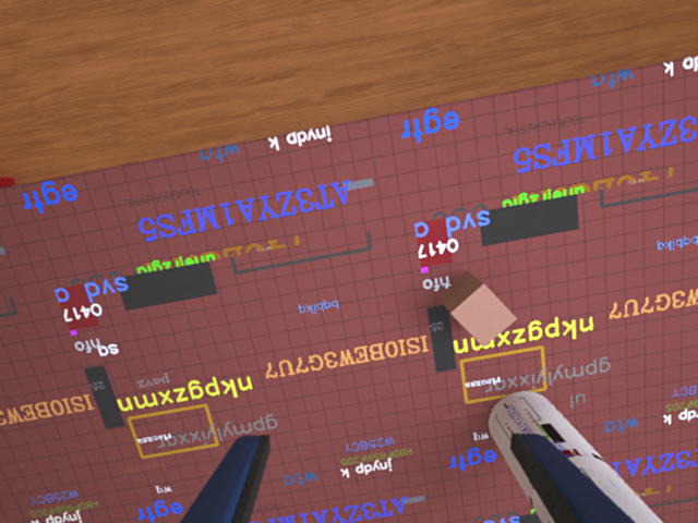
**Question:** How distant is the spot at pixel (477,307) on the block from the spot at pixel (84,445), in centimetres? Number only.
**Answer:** 32.5

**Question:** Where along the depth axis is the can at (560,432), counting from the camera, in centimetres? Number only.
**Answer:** 24

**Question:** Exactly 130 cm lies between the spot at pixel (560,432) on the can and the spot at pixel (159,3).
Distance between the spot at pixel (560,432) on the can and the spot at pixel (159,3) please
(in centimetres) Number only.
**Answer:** 130

